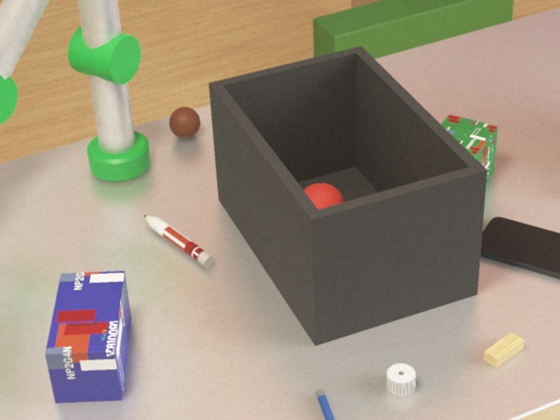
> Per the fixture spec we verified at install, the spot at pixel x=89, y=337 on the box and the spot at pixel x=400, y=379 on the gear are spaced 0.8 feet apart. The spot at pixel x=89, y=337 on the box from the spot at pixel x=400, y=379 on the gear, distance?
0.8 feet.
